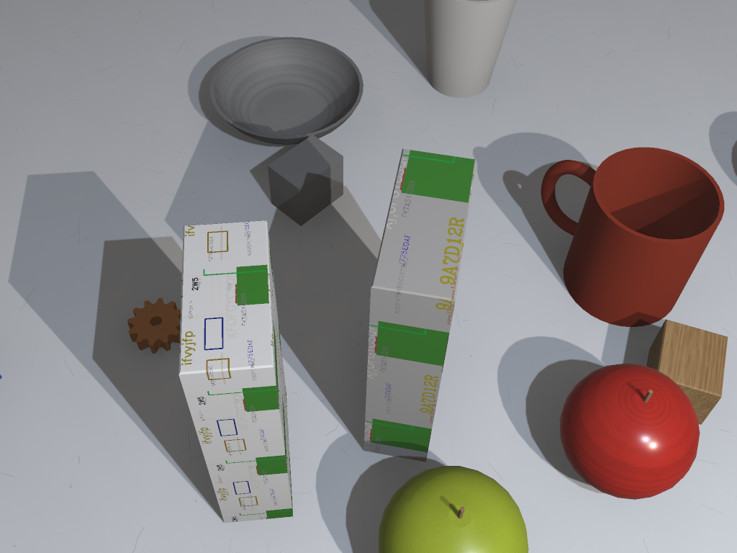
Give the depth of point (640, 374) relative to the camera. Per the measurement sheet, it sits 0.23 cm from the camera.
I think there's been a mix-up: it looks like 48.8 cm, not 0.23 cm.
